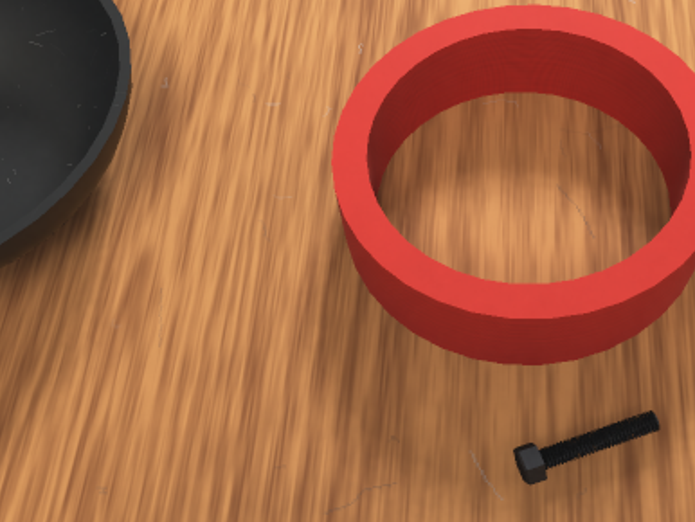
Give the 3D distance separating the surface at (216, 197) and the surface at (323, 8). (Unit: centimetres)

Straight line: 7.5 centimetres.

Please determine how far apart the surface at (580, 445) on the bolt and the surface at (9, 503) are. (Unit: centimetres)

Straight line: 13.2 centimetres.

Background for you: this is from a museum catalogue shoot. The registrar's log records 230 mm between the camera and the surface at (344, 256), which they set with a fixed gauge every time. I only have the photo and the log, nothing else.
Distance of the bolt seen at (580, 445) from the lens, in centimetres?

It's 19 centimetres away.

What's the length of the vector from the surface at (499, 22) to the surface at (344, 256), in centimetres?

I get 7.3 centimetres.

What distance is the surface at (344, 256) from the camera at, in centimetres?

23 centimetres from the camera.

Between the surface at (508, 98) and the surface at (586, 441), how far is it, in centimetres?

10.5 centimetres

